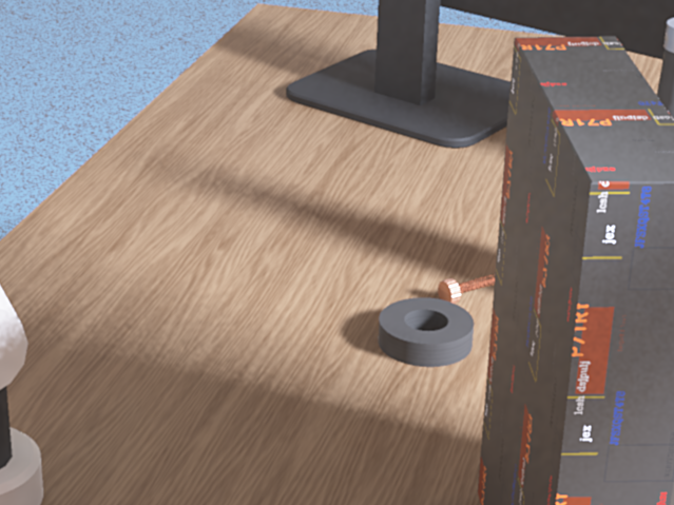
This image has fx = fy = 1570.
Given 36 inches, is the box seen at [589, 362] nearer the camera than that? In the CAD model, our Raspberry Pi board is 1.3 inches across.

yes

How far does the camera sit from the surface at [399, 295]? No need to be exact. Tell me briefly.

About 48 inches.

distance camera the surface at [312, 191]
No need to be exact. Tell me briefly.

About 54 inches from the camera.

